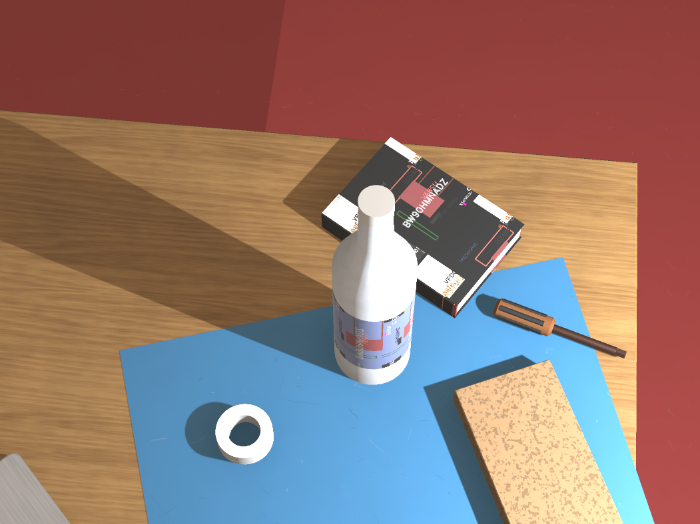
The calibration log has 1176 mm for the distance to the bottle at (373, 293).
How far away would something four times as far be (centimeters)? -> 470.4 cm
